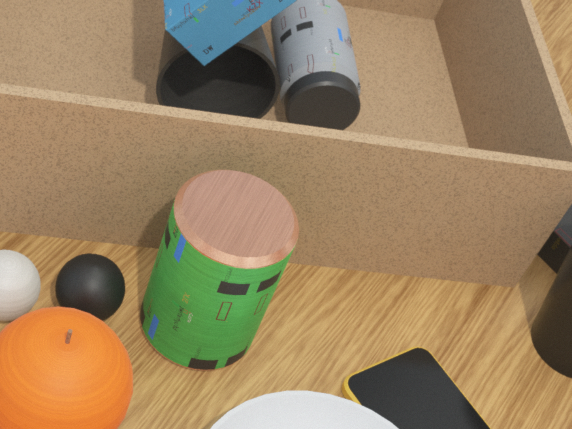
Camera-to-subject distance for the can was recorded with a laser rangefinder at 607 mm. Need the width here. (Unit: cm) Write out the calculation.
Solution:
Distance from the camera = 60.7 cm (from the question)
Endpoints: (158, 251), (275, 290)
Apparent span = √((275 - 158)² + (290 - 251)²) = 123 px
Focal length ≈ 1200 px
Physical span = distance from the camera × apparent span / focal length = 60.7 × 123 / 1200 = 6.2 cm
